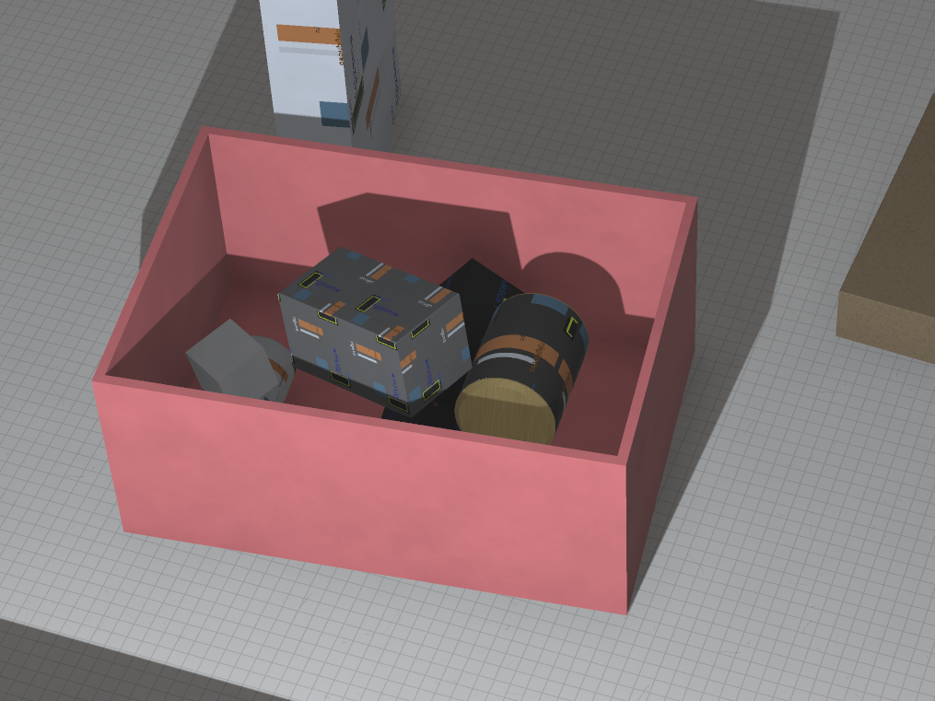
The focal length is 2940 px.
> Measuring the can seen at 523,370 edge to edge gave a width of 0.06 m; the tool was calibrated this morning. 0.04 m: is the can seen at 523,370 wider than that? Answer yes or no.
Yes
